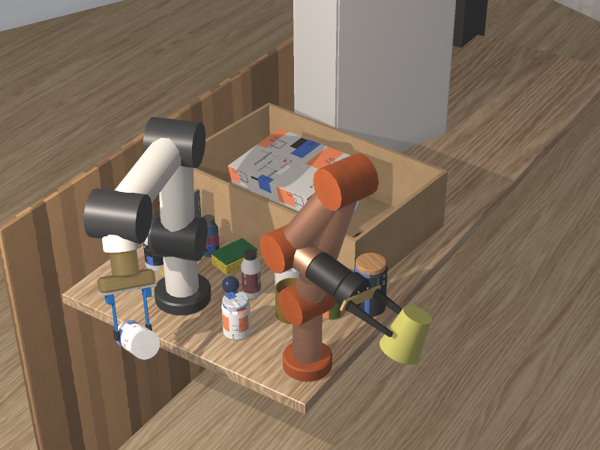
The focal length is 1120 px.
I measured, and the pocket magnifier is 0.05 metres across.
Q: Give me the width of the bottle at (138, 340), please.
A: 0.06 metres.
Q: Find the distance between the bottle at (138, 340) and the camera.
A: 2.3 metres.
